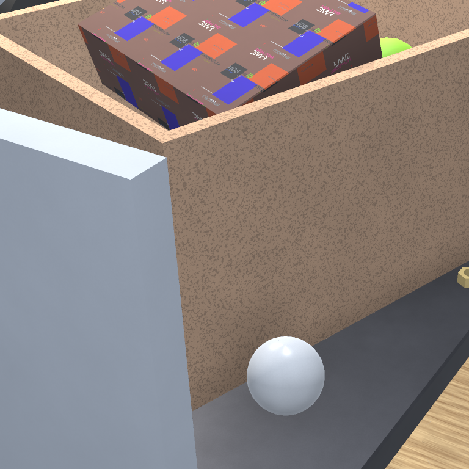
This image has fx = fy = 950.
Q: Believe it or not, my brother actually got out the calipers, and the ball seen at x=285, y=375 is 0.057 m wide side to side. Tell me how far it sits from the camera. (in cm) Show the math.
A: Actual span = 5.7 cm (your figure)
Endpoints: (258, 403), (313, 348)
Apparent span = sqrt((313 - 258)^2 + (403 - 348)^2) = 78 px
Depth = focal length * actual span / apparent span = 950 * 5.7 / 78 = 69.4 cm
